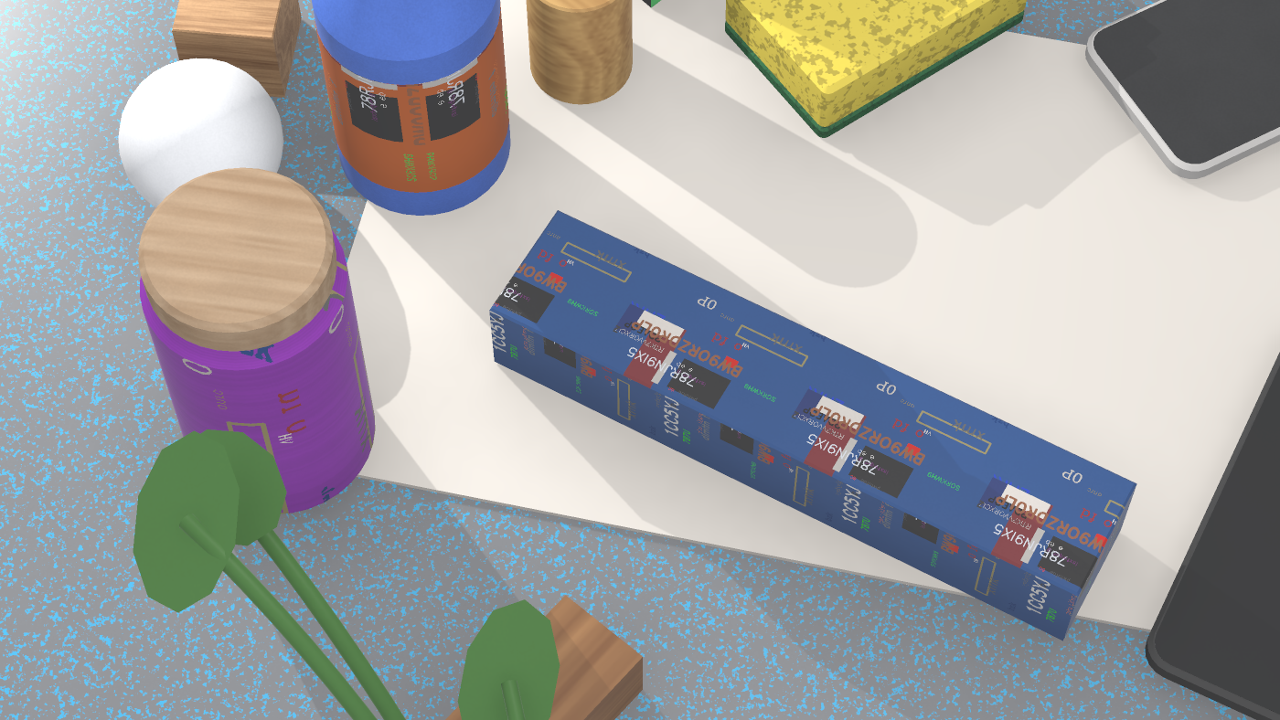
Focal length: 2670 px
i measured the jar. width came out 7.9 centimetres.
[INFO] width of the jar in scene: 7.9 centimetres
